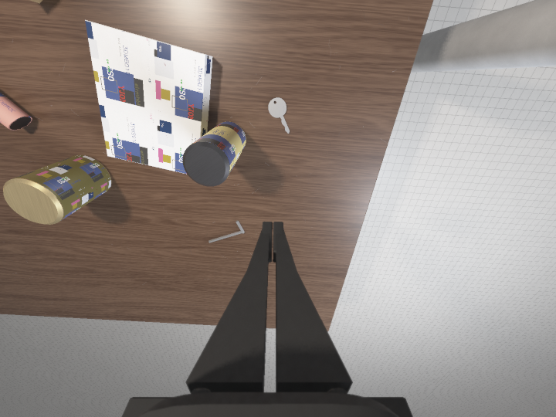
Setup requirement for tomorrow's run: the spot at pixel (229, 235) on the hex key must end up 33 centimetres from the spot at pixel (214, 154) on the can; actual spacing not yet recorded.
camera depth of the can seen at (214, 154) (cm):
24
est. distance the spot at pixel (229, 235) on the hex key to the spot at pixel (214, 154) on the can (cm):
25
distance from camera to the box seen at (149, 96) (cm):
30
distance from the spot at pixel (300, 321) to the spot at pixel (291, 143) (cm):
32
